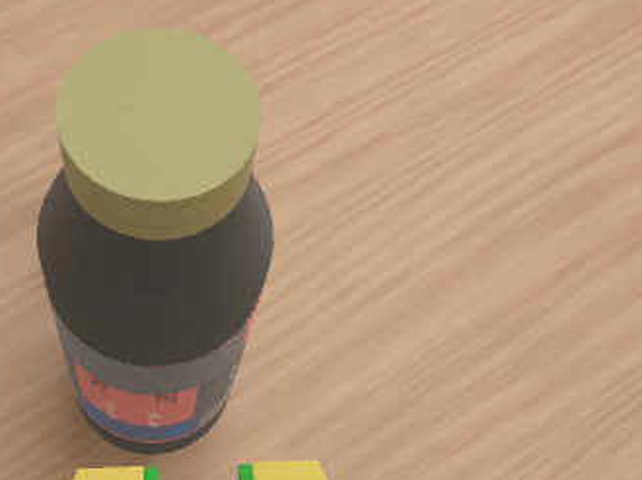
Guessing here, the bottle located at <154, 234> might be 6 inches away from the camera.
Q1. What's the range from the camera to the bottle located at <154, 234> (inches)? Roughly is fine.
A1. 5 inches

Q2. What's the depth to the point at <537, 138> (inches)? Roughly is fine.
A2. 12 inches

